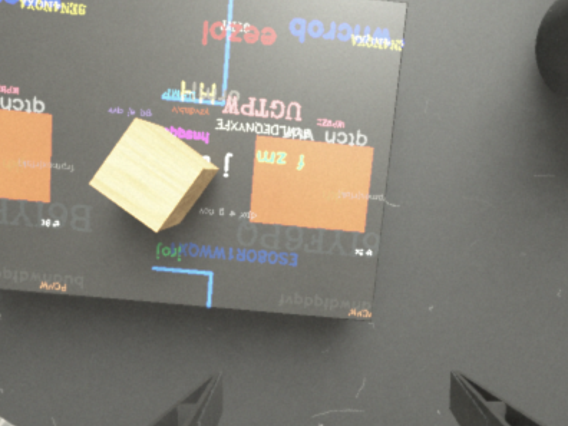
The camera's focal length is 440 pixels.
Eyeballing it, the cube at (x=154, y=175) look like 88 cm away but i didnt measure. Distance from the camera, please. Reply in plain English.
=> Its depth is about 20 cm.
